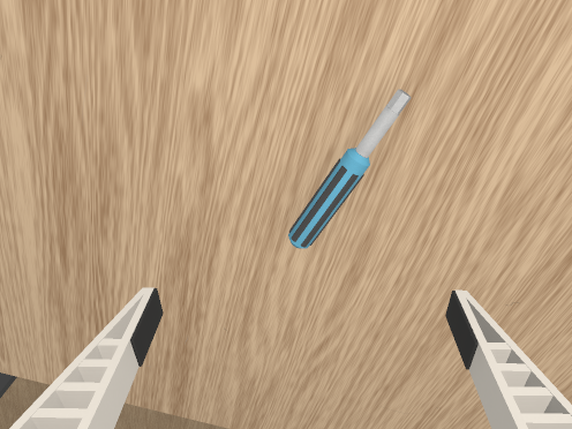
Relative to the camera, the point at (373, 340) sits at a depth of 0.311 m.
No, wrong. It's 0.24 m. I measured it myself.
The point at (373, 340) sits 0.24 m from the camera.
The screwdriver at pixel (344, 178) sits 0.173 m from the camera.
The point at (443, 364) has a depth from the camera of 0.244 m.
